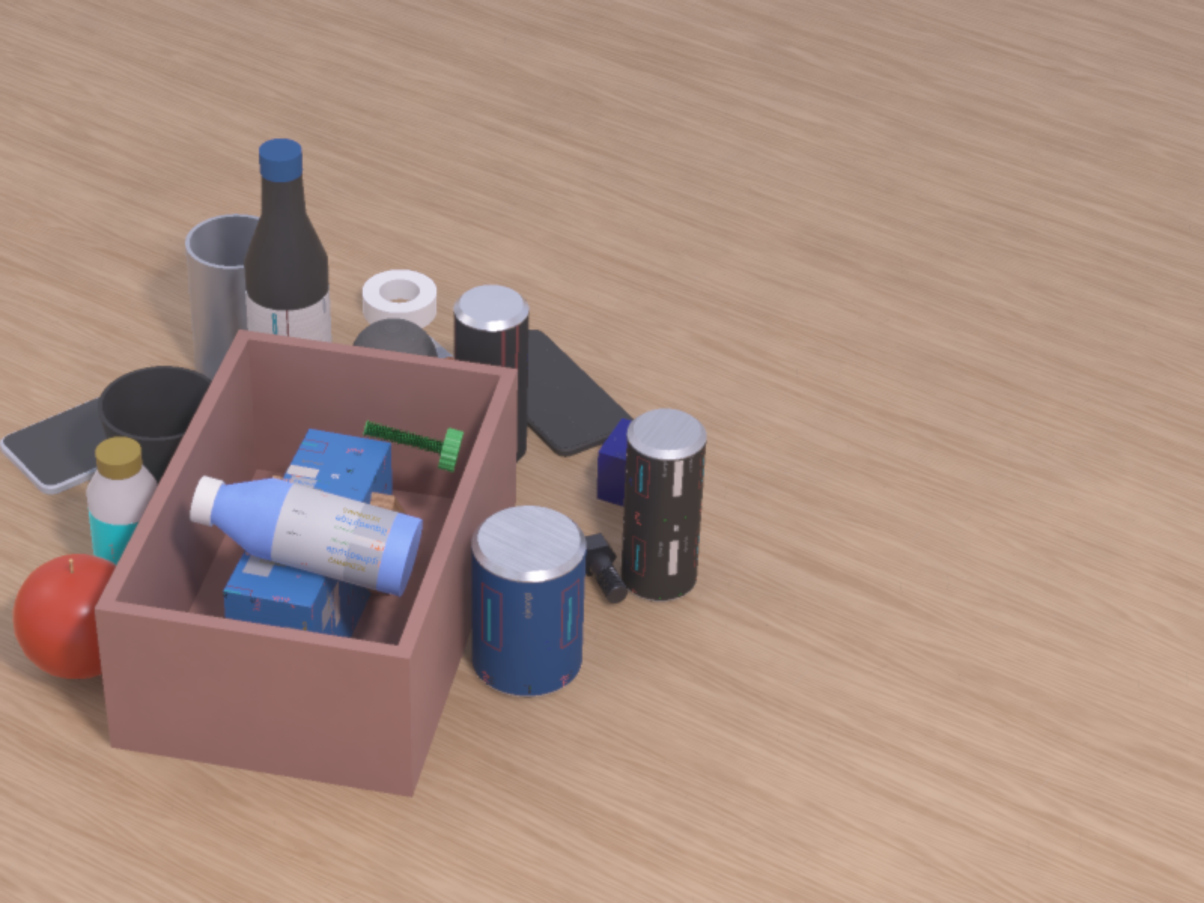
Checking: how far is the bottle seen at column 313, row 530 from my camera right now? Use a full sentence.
The distance between the lens and the bottle seen at column 313, row 530 is 5.6 ft.
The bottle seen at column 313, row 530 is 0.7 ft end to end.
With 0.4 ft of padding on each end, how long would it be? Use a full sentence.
That comes to 1.5 ft.
